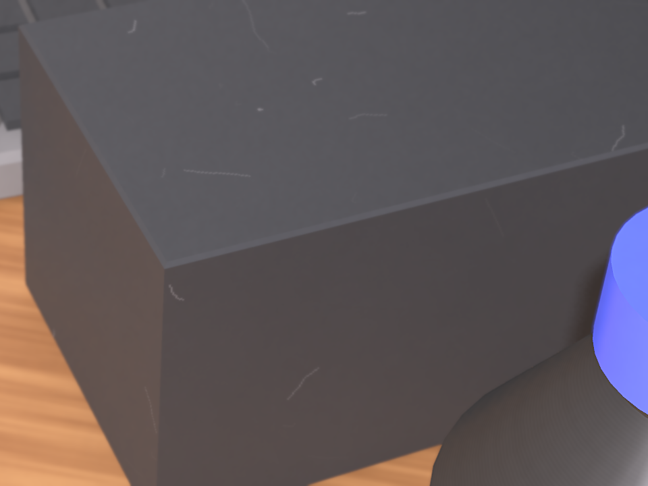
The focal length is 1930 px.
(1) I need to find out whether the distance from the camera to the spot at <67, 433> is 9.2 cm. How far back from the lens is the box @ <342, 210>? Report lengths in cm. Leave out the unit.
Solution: 35.4
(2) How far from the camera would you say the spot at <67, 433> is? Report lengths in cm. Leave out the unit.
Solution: 40.5
